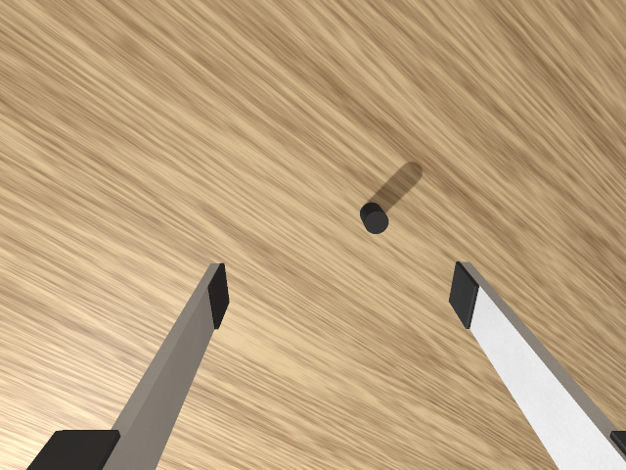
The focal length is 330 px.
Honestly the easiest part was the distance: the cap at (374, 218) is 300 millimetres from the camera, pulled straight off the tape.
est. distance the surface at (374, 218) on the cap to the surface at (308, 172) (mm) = 74
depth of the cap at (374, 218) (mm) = 300
